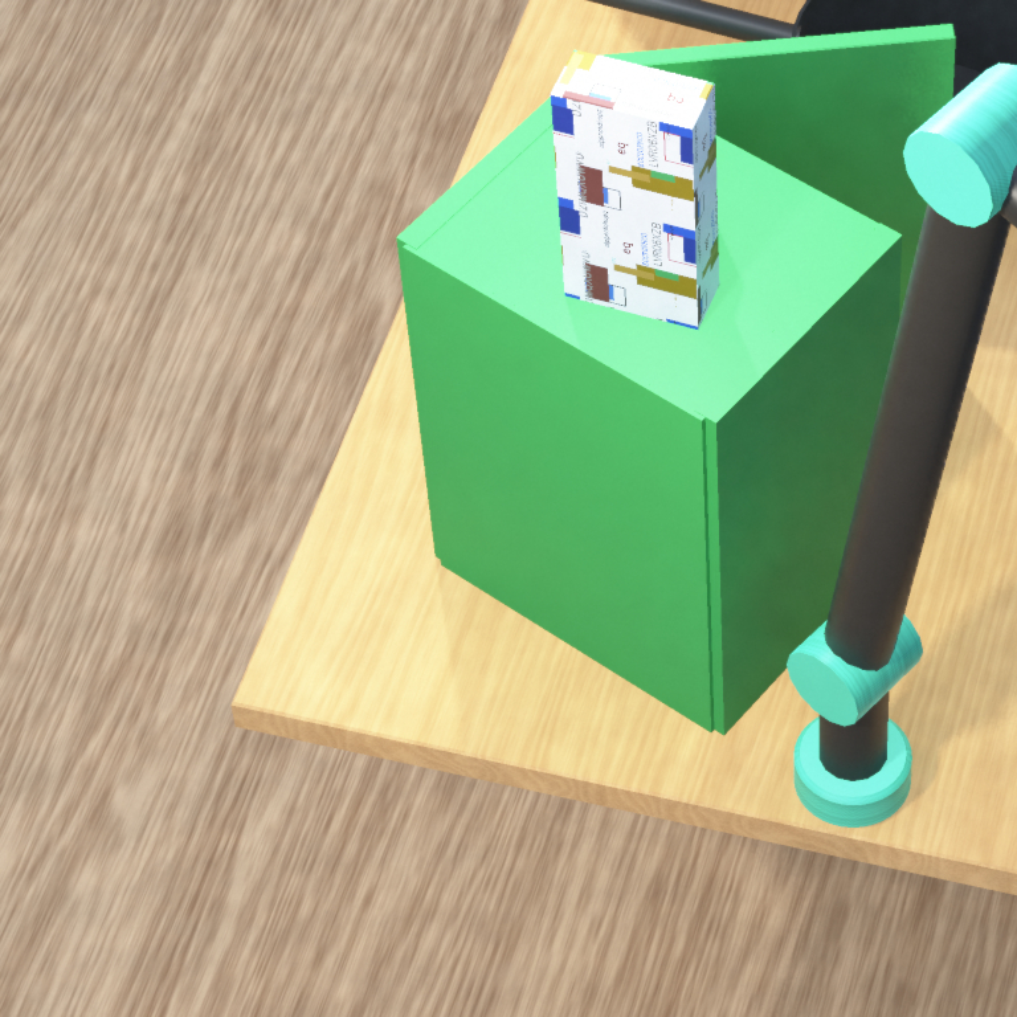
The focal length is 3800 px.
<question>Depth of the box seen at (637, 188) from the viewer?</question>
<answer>232 cm</answer>
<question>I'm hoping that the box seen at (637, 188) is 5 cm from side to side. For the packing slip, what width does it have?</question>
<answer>10 cm</answer>
